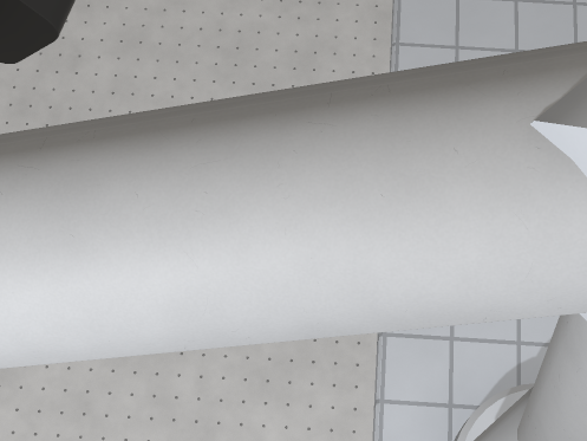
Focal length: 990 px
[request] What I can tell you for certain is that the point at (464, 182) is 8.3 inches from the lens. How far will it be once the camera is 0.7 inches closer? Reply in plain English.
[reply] That comes to 7.6 inches.
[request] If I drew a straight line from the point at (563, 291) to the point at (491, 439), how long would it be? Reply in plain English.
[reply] I get 11.6 inches.
